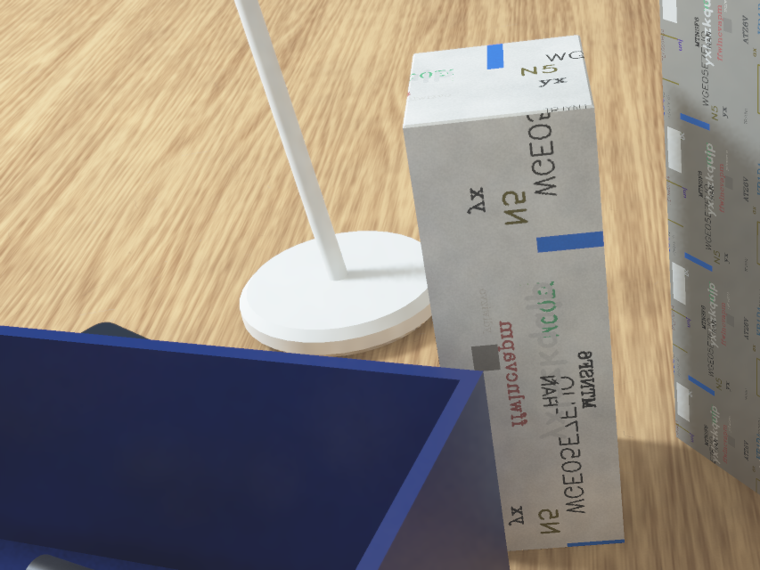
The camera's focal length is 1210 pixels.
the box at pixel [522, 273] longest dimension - 0.208m.
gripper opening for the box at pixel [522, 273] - 0.065m.
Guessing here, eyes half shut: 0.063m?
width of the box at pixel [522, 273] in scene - 0.065m.
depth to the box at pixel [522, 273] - 0.442m.
